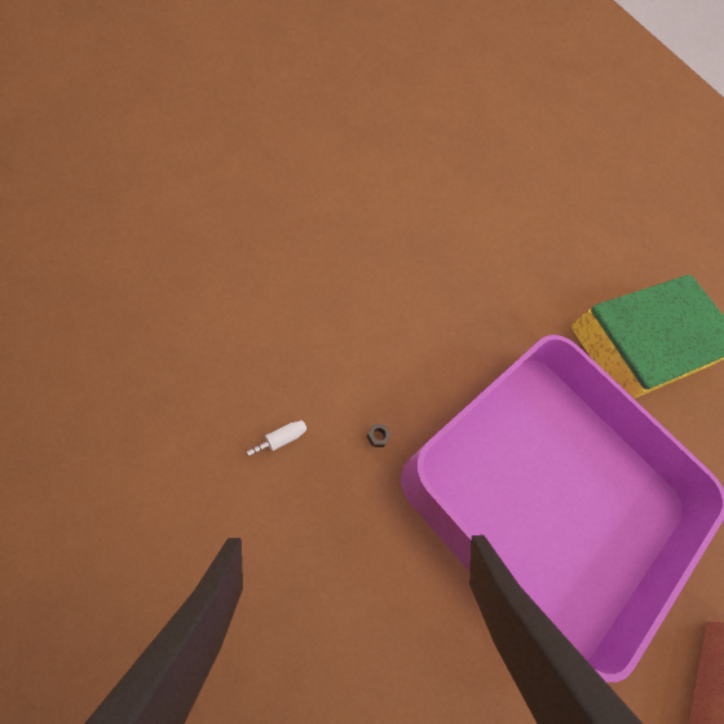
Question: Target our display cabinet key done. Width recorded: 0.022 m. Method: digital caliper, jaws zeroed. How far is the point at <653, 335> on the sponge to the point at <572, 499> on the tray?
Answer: The segment joining the point at <653, 335> on the sponge and the point at <572, 499> on the tray has a length of 0.137 m.

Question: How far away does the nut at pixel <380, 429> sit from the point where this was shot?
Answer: Along the camera's viewing axis, the nut at pixel <380, 429> is 0.308 m out.

